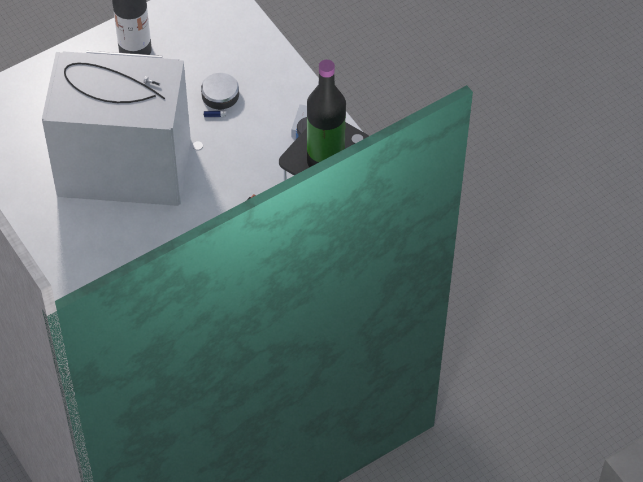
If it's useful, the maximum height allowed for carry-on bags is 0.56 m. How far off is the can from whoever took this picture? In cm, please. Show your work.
Real size ≈ 8.4 cm
Opposite edges: (201, 91), (238, 91)
Size in the image = 238 − 201 = 37 px
Focal length ≈ 1870 px
Depth = focal length × real size ÷ size in the image = 1870 × 8.4 ÷ 37 = 424.5 cm
